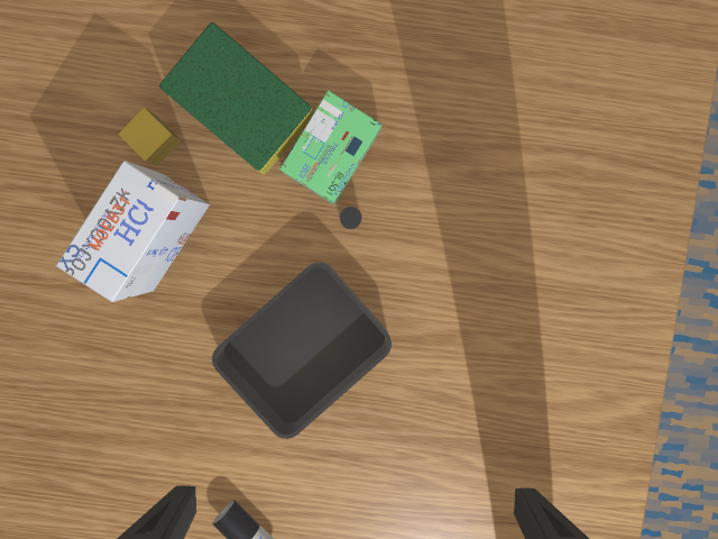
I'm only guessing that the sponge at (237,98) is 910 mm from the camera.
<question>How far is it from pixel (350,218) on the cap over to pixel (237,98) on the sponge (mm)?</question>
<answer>129 mm.</answer>
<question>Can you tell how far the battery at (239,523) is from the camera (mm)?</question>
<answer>489 mm.</answer>
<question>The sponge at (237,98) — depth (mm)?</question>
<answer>459 mm.</answer>
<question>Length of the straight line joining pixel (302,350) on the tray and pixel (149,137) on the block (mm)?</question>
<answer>214 mm.</answer>
